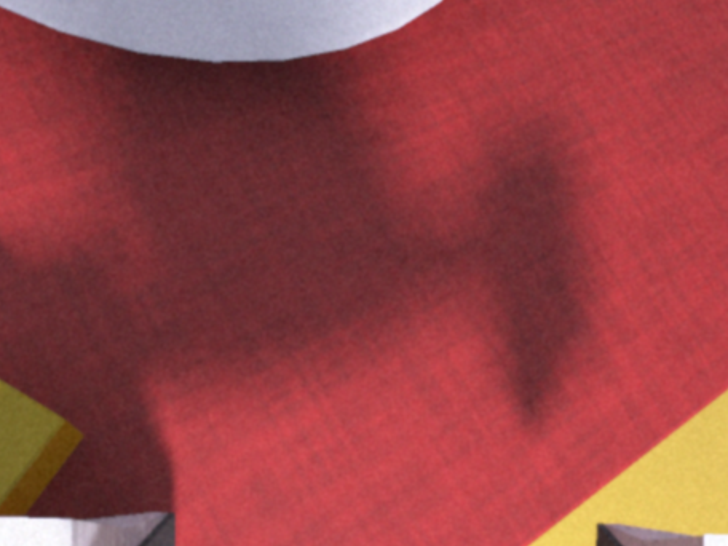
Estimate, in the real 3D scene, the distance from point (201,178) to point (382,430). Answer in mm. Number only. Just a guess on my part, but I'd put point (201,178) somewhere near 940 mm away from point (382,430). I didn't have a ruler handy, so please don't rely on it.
86
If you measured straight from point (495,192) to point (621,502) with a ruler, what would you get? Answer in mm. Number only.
835
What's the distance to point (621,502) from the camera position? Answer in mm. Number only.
902
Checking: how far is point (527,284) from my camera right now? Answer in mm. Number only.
203
